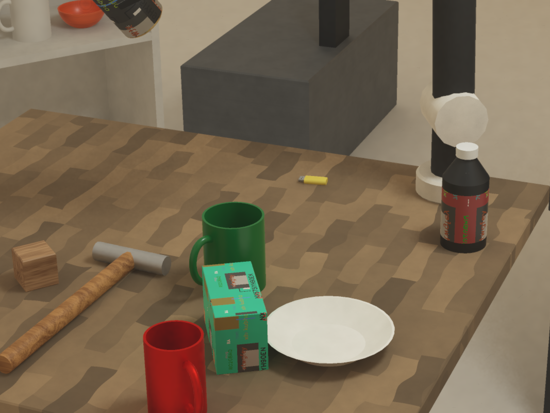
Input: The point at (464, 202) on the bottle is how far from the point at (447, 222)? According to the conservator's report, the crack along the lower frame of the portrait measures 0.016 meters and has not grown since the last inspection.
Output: approx. 0.04 meters
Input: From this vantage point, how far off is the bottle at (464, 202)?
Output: approx. 1.91 meters
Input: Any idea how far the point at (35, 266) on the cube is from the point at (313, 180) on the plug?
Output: approx. 0.49 meters
